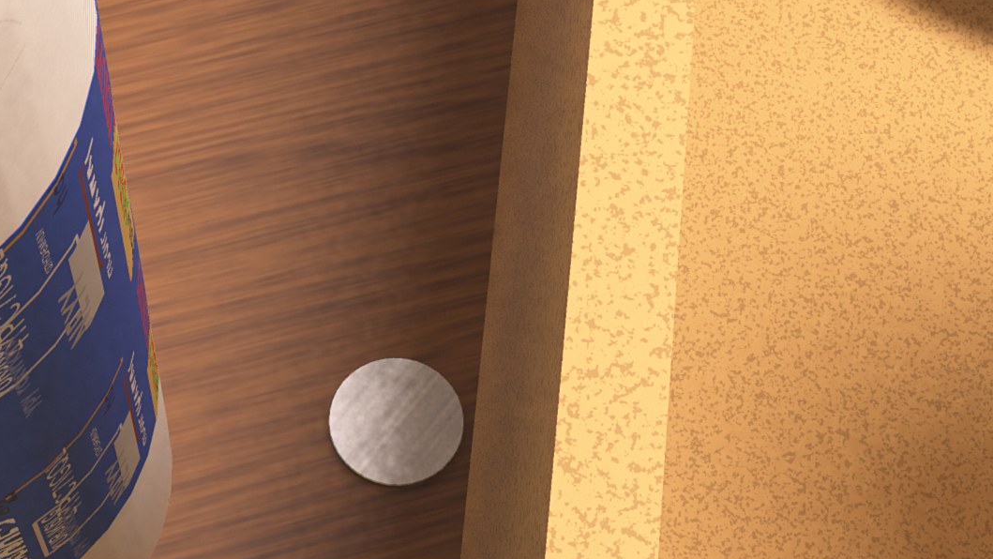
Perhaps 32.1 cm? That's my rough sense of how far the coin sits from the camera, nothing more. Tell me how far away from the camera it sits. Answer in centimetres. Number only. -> 37.1
